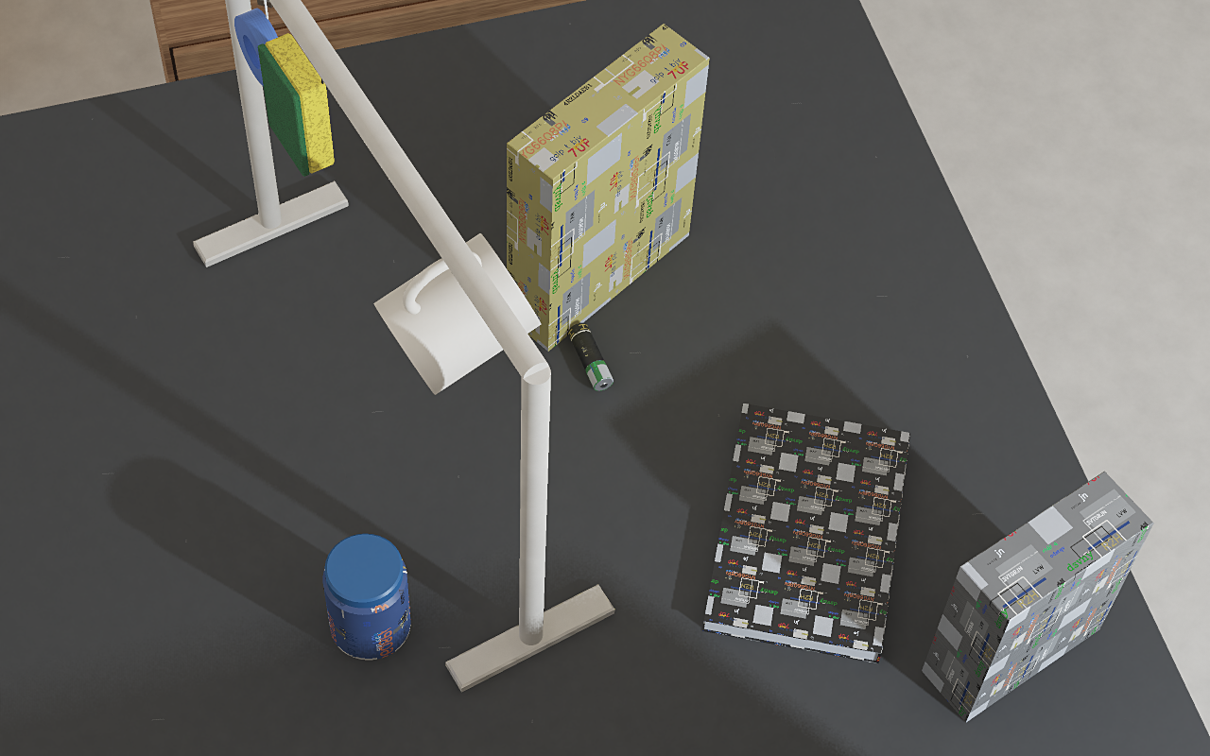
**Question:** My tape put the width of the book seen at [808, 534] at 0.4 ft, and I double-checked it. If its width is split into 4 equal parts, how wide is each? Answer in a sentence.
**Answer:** Going by the figure you gave, it's 0.1 ft.

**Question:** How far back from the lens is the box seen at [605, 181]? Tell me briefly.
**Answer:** 5 ft.

